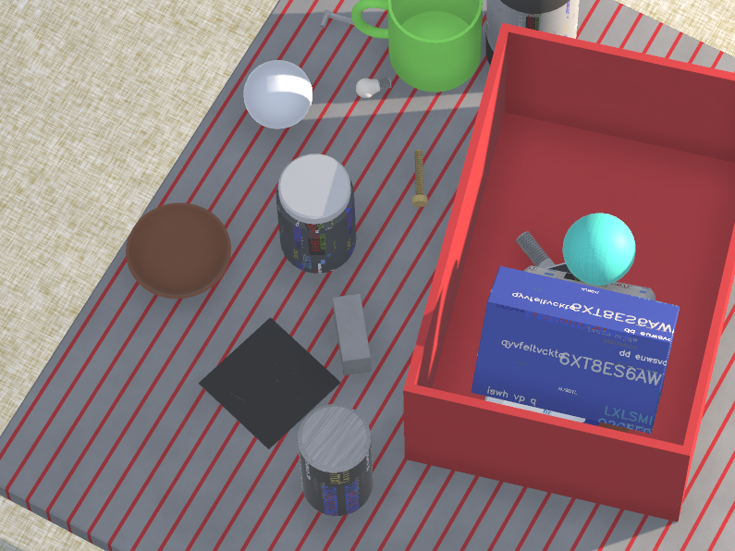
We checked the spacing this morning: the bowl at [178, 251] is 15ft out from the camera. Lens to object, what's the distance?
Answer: 15ft
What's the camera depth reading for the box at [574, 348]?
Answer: ~14ft
